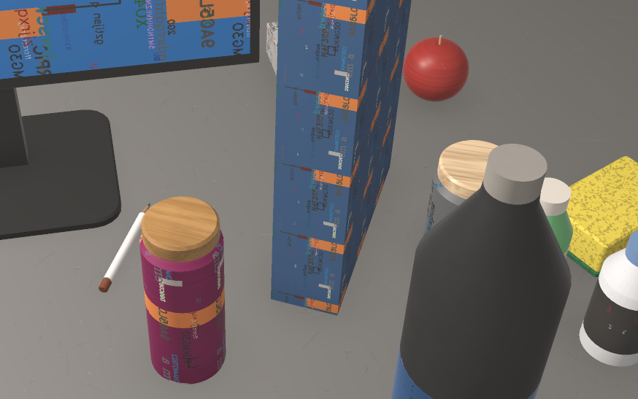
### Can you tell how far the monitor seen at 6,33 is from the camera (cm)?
It's roughly 84.8 cm from the lens.

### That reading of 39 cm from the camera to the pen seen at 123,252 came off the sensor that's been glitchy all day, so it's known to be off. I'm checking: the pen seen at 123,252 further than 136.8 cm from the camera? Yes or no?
no

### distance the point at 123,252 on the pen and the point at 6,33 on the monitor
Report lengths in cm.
It's about 21.2 cm.

